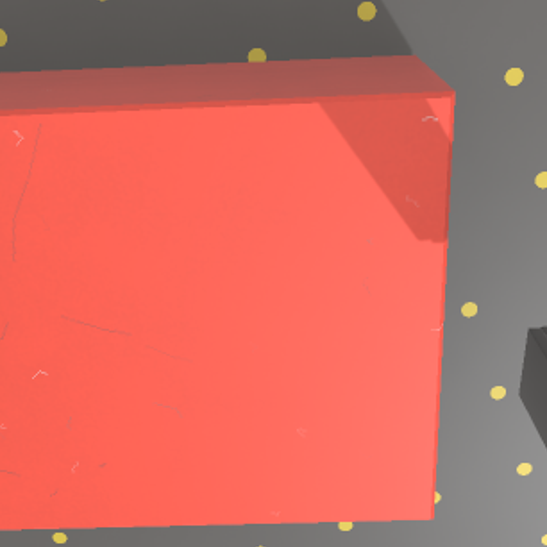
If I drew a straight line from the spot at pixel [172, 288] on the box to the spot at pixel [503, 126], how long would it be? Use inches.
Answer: Approximately 3.1 in.
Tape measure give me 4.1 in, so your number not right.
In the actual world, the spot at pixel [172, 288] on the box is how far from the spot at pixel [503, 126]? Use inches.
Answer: 4.1 in.
